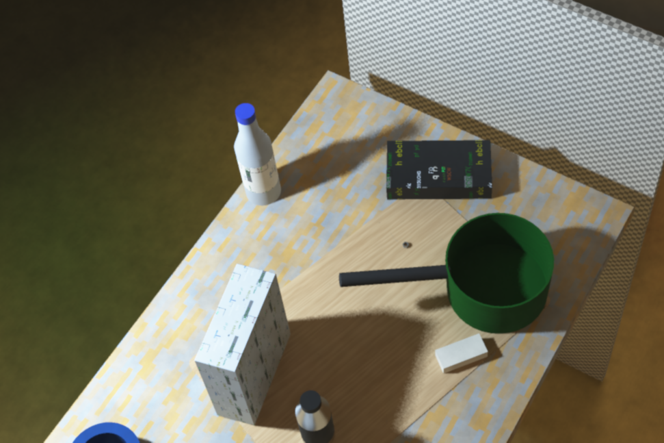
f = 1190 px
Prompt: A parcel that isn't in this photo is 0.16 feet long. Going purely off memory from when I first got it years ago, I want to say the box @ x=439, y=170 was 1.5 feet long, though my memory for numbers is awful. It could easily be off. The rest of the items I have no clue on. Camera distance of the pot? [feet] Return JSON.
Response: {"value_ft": 6.4}

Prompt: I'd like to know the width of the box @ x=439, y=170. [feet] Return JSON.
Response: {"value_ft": 0.3}

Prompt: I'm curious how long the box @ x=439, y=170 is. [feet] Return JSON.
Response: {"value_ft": 0.6}

